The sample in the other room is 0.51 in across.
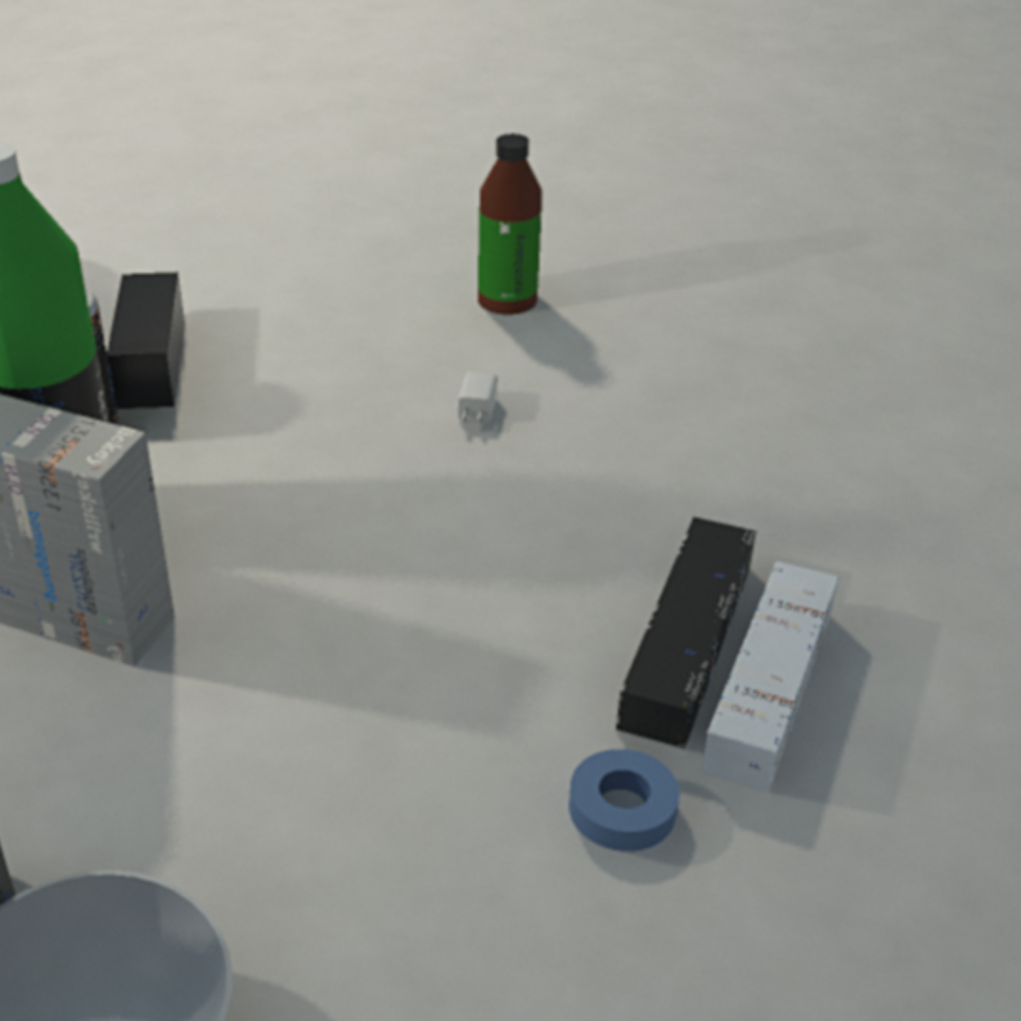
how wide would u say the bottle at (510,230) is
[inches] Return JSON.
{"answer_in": 2.1}

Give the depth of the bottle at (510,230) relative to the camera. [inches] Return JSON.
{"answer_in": 52.6}

